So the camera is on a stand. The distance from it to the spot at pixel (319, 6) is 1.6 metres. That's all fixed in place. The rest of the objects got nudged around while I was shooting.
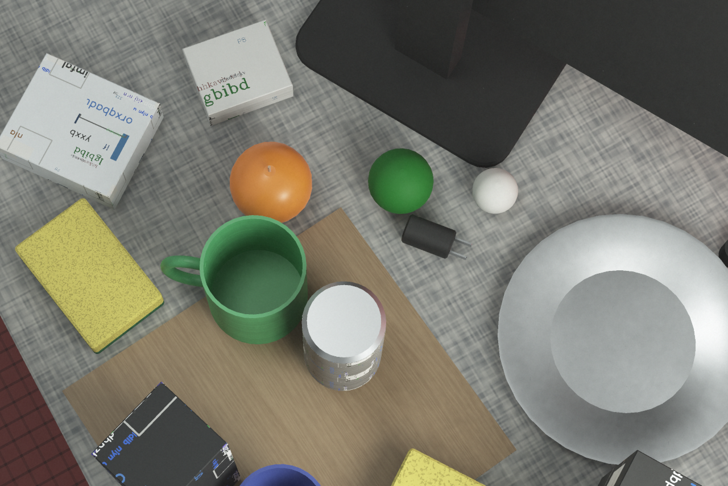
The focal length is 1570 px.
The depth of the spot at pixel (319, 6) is 1.6 metres.
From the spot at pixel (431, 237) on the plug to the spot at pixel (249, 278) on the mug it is 0.18 metres.
